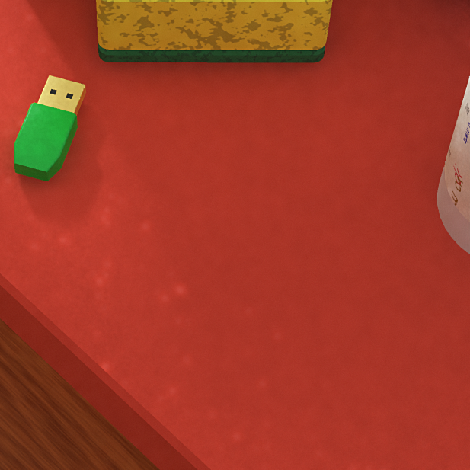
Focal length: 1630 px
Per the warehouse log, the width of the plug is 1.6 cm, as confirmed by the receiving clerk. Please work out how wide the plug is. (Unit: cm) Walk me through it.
True size = 1.6 cm (given)
No estimate is needed, so the answer is 1.6 cm.
